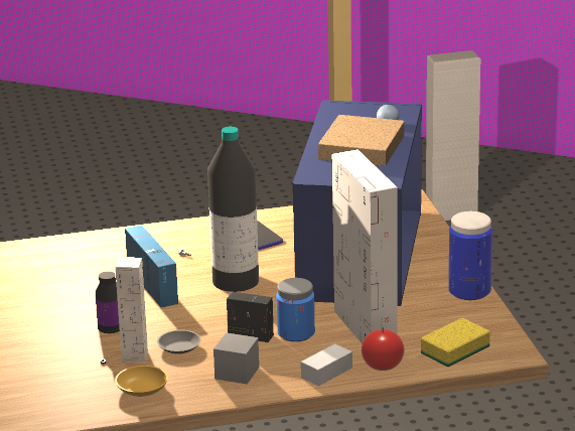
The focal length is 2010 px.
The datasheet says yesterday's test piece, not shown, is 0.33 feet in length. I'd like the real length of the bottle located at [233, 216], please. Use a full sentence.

The true length of the bottle located at [233, 216], not its pixel size, is 1 foot.

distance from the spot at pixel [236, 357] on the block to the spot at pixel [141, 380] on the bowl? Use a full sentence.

In the real scene, the spot at pixel [236, 357] on the block and the spot at pixel [141, 380] on the bowl are separated by 0.6 feet, point to point.

